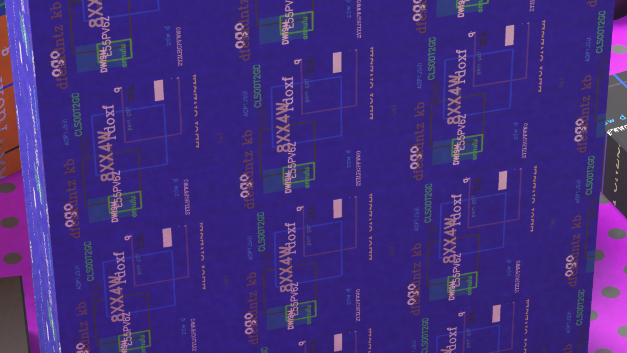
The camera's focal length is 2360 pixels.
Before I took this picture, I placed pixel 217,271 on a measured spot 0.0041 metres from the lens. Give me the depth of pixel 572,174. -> 0.71 metres
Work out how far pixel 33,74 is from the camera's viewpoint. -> 0.642 metres
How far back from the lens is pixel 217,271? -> 0.0041 metres can't be right. It looks like about 0.695 metres.
